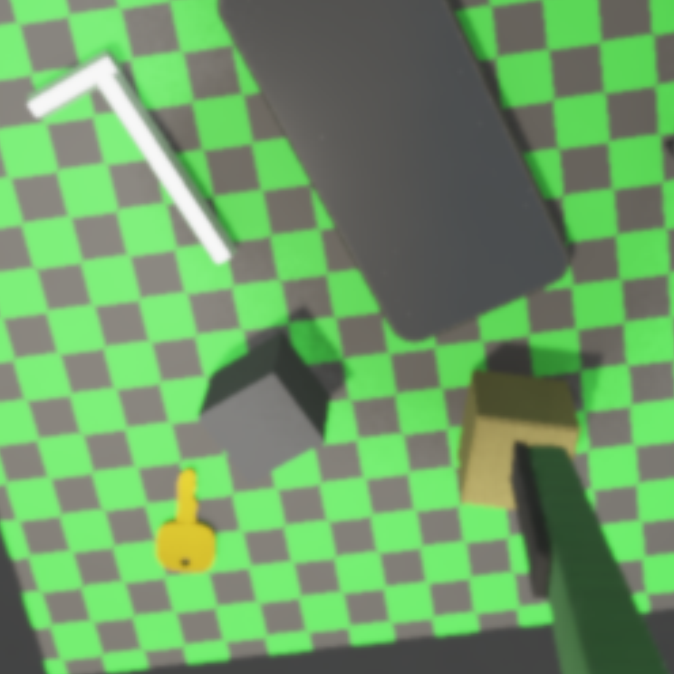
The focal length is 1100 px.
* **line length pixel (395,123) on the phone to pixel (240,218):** 65 mm
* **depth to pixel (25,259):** 393 mm
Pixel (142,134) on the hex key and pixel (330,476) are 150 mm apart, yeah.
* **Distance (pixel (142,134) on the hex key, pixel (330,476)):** 150 mm
